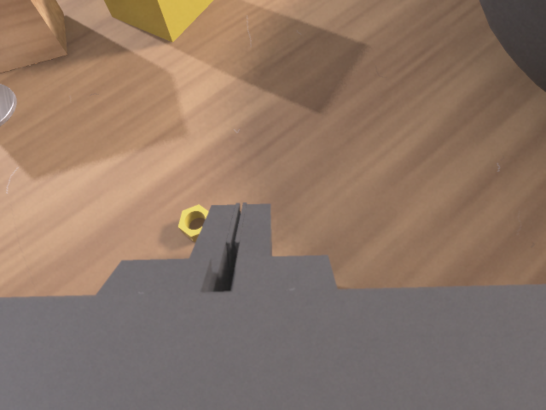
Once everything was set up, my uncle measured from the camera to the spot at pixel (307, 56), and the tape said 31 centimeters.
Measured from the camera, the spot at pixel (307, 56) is 31 centimeters away.
